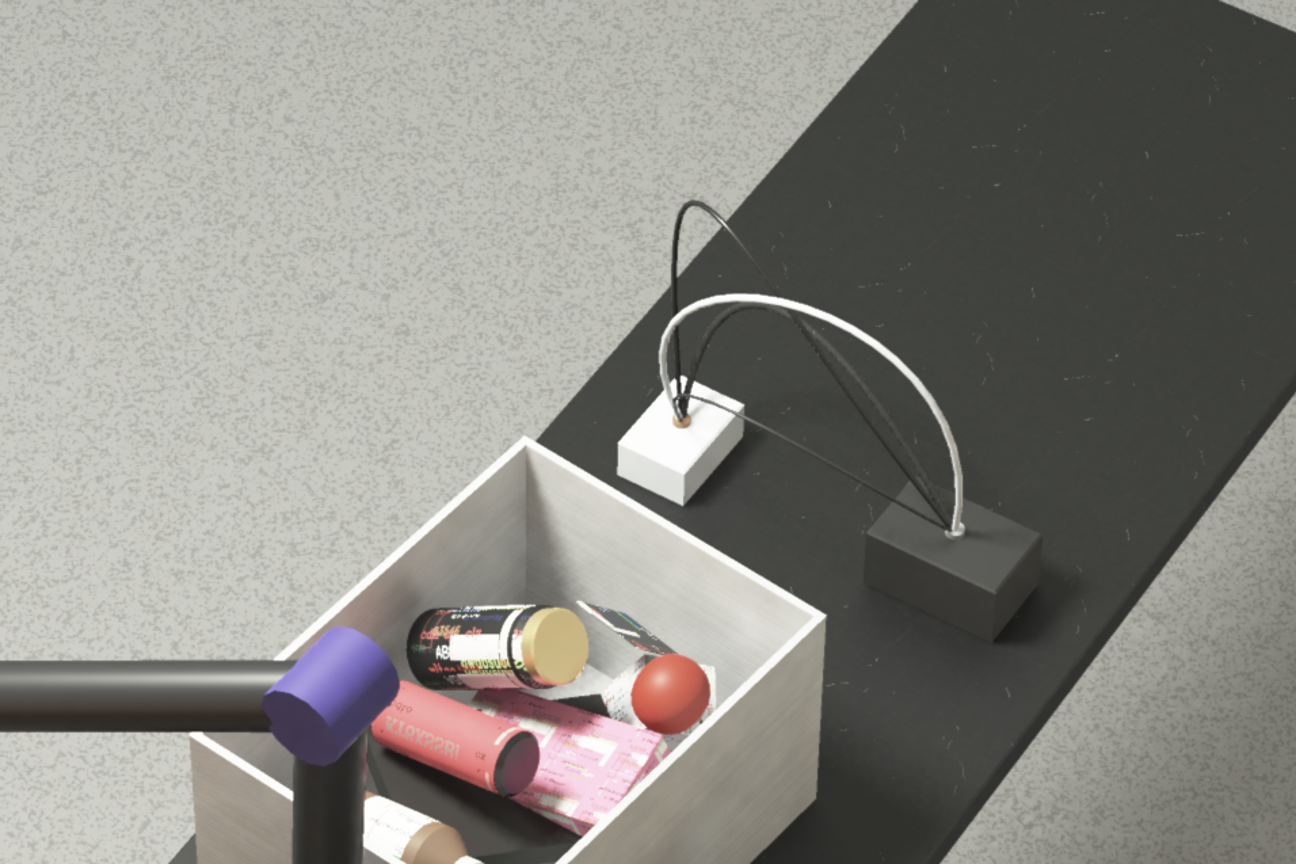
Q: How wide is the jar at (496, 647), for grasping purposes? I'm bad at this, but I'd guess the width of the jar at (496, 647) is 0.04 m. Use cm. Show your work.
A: Depth ≈ 469.7 cm
Opposite edges: (496, 607), (498, 690)
Size in pixels = √((498 - 496)² + (690 - 607)²) = 83 px
Focal length ≈ 6070 px
Actual size = depth × size in pixels / focal length = 469.7 × 83 / 6070 = 6.4 cm
